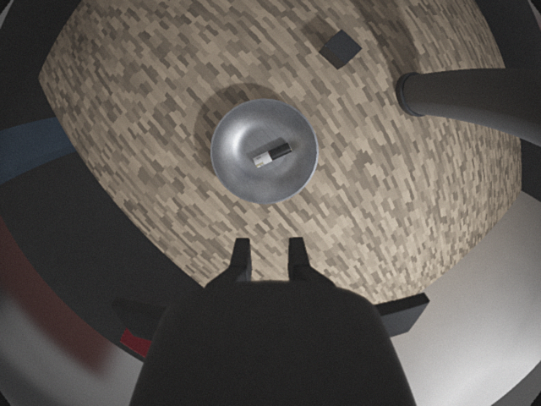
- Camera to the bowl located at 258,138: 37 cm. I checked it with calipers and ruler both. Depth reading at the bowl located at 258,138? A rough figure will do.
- 37 cm
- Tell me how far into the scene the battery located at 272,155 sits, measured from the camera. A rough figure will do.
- 36 cm
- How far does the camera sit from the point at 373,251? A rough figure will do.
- 49 cm
